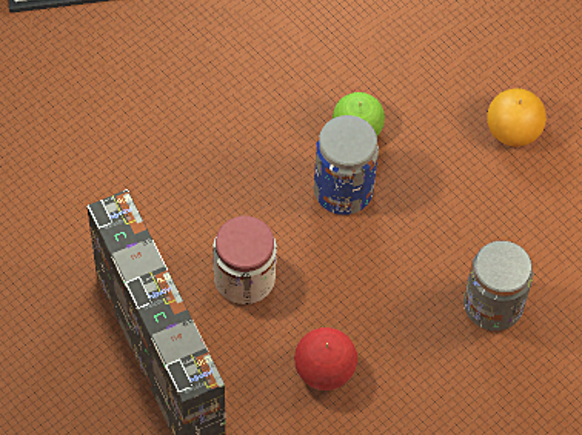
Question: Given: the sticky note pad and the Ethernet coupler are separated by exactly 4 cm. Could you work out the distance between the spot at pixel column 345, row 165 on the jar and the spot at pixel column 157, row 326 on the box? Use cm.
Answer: As the crow flies, the spot at pixel column 345, row 165 on the jar to the spot at pixel column 157, row 326 on the box is 35 cm.

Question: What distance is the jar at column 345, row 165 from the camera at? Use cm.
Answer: The distance between the lens and the jar at column 345, row 165 is 255 cm.

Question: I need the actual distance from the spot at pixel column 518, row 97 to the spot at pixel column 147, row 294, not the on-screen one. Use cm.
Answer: In the real scene, the spot at pixel column 518, row 97 and the spot at pixel column 147, row 294 are separated by 61 cm, point to point.

